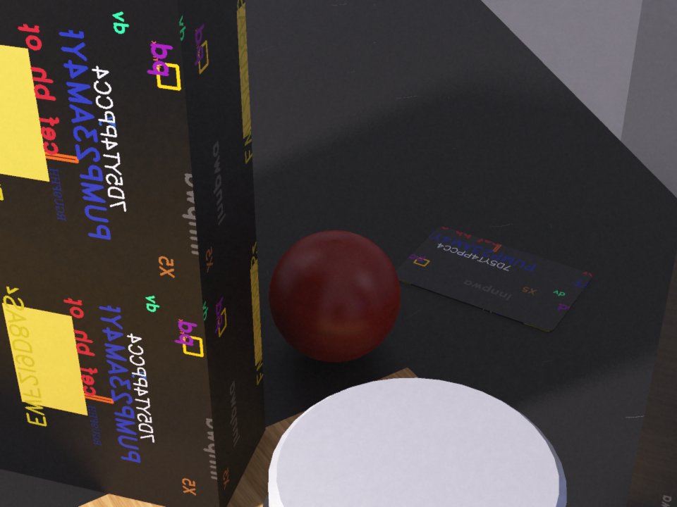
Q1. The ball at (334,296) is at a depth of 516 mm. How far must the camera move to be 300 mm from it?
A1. 216 mm

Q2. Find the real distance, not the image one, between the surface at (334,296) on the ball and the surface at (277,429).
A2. around 63 mm

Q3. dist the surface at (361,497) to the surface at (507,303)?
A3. around 316 mm

